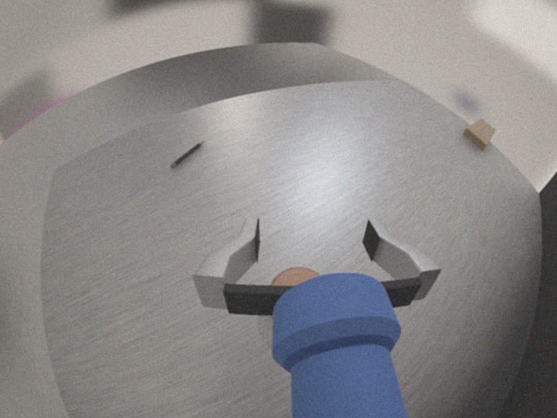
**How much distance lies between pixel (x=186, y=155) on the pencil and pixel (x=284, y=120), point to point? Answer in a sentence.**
Measured point to point, pixel (x=186, y=155) on the pencil and pixel (x=284, y=120) are 11.5 inches apart.

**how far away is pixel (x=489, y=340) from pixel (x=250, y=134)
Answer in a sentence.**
Measured point to point, pixel (x=250, y=134) and pixel (x=489, y=340) are 29 inches apart.

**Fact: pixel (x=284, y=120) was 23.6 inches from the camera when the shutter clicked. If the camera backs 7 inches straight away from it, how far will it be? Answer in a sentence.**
That comes to 30.6 inches.

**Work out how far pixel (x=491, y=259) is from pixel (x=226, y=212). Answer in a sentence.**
The Euclidean distance from pixel (x=491, y=259) to pixel (x=226, y=212) measures 24.8 inches.

